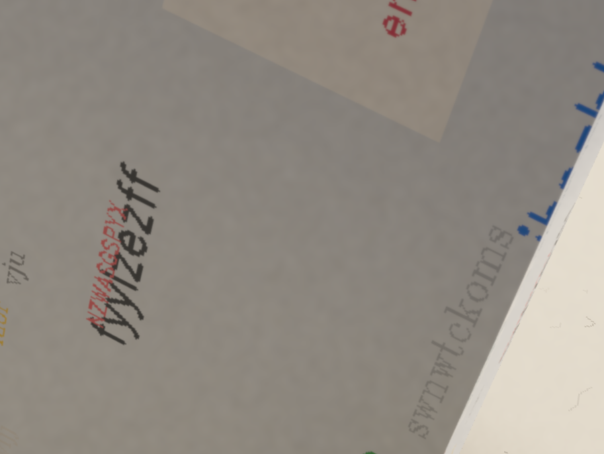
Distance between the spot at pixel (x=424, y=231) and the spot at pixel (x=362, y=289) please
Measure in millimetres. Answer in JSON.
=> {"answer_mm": 19}
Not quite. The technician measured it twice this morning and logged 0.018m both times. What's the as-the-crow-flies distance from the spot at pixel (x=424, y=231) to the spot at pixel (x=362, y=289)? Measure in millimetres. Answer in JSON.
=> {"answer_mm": 18}
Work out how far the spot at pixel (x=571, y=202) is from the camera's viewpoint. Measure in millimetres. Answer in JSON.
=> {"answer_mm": 273}
